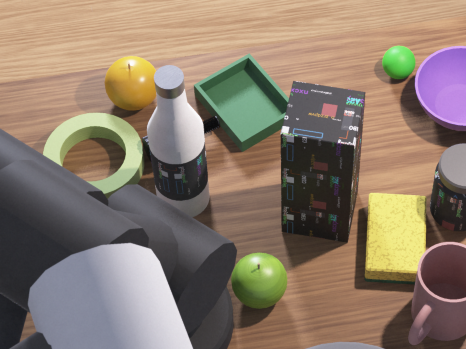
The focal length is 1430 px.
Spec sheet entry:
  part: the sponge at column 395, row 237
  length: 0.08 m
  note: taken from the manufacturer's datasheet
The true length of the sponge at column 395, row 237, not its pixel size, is 0.08 m.
